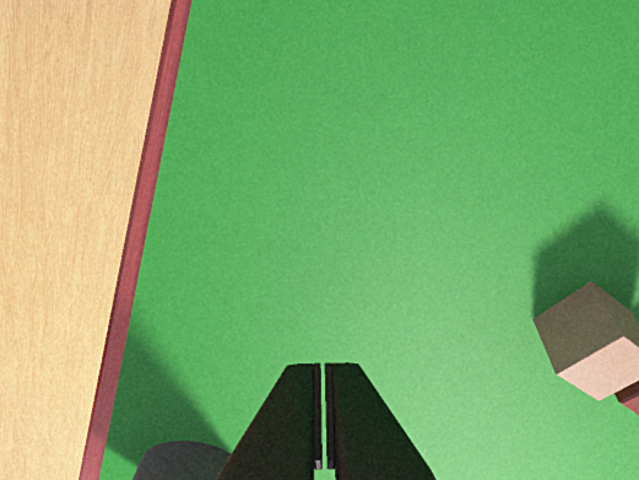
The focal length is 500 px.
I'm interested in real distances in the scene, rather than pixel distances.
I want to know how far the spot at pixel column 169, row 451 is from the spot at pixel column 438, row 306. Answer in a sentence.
It comes to 18.9 cm.
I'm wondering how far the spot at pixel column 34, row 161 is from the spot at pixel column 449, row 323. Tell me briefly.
~98.6 cm
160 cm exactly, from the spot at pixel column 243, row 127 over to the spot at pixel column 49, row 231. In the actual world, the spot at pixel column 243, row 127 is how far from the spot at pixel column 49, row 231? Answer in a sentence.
It's 160 cm.
